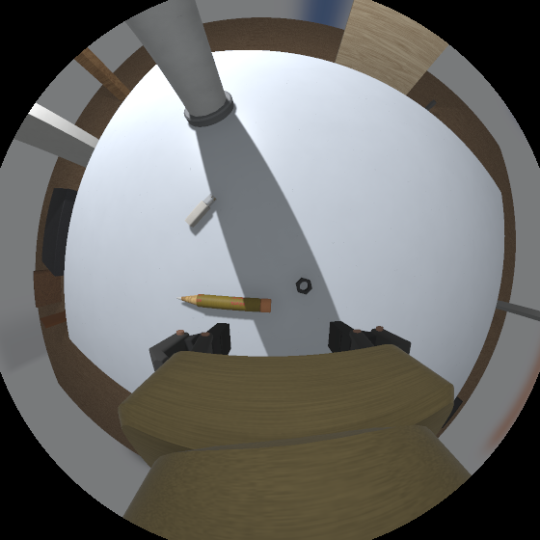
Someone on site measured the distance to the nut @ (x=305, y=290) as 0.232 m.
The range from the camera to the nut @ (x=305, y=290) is 0.232 m.
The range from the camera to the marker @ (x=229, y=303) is 0.226 m.
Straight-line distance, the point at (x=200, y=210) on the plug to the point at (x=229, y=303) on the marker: 0.131 m.
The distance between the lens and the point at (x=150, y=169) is 0.232 m.
